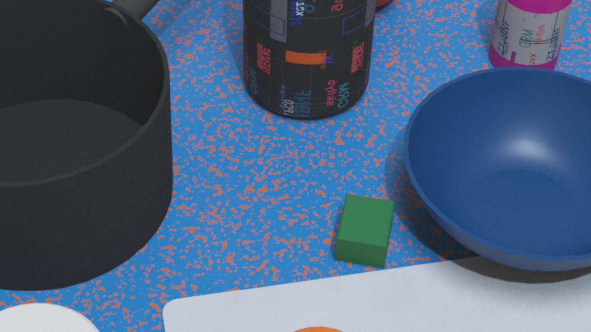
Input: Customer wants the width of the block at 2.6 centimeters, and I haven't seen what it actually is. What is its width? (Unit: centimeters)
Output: Something like 3 centimeters.
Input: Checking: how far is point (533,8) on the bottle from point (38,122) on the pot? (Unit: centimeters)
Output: Roughly 34 centimeters in a straight line.
